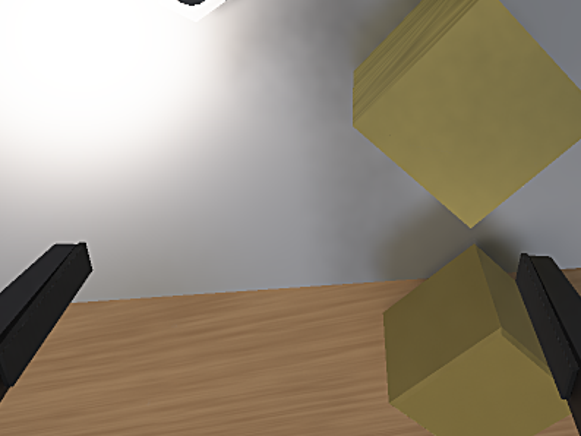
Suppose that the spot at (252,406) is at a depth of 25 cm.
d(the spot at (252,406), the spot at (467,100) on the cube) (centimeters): 17.4
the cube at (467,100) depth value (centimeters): 12.5
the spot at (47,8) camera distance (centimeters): 16.7
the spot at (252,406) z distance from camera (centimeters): 25
